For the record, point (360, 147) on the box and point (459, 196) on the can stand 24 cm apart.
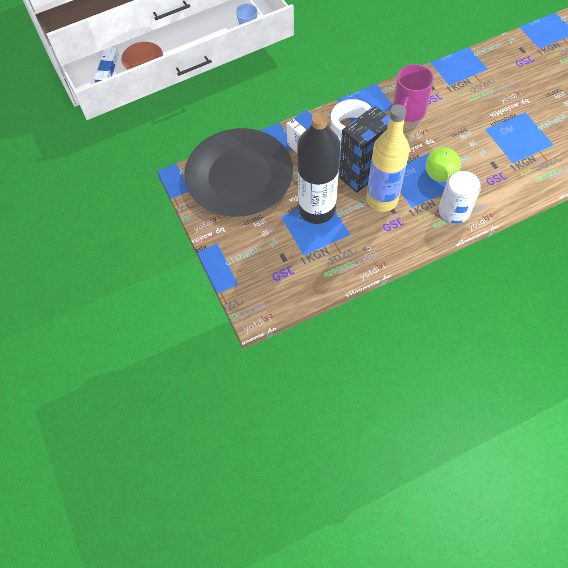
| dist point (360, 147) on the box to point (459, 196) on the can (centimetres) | 24 |
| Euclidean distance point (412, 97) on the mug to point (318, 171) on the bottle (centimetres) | 40 |
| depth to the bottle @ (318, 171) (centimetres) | 133 |
